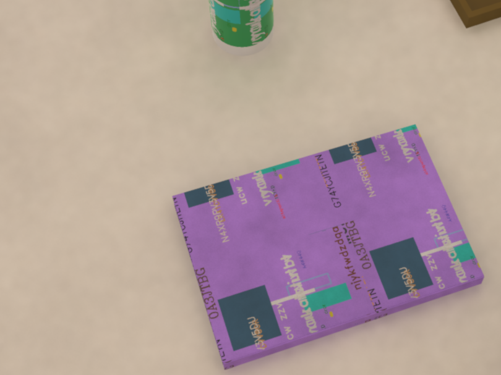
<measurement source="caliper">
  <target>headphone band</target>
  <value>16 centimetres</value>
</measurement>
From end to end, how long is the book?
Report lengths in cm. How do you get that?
Depth ≈ 85.9 cm
Edges: (198, 283), (449, 199)
Size in pixels = sqrt((449 - 198)^2 + (283 - 199)^2) = 265 px
Focal length ≈ 1010 px
Physical size = depth * size in pixels / focal length = 85.9 * 265 / 1010 = 22.5 cm
